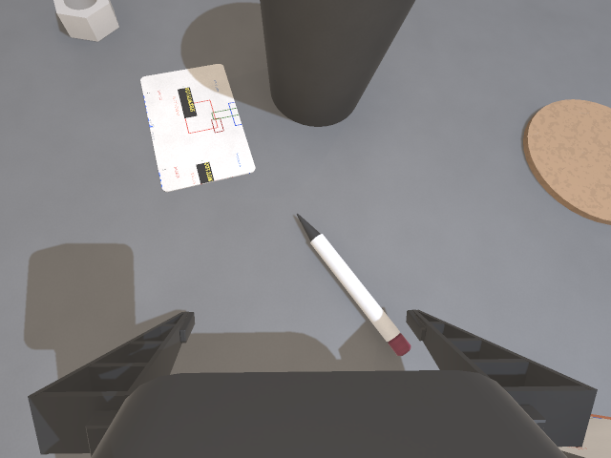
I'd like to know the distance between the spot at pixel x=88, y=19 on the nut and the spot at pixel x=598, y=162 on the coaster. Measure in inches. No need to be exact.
13
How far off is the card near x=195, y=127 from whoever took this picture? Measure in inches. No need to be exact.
8
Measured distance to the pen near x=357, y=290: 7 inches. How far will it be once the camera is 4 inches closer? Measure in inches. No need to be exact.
3
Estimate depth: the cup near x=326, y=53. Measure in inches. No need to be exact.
6
